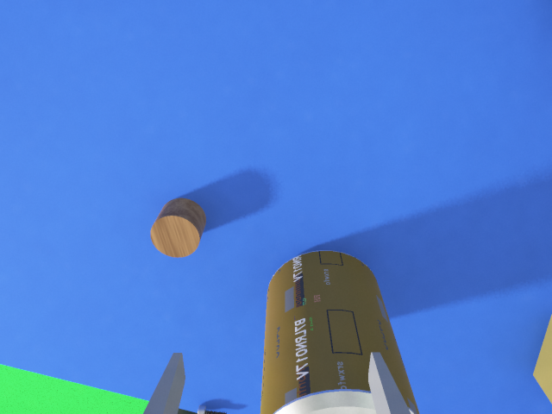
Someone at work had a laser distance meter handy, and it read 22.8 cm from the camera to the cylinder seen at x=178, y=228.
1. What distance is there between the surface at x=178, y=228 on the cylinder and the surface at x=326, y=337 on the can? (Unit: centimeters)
10 cm.
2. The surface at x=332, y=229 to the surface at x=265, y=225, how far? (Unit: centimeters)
4.2 cm.
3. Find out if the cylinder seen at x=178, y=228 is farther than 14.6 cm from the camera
Yes.
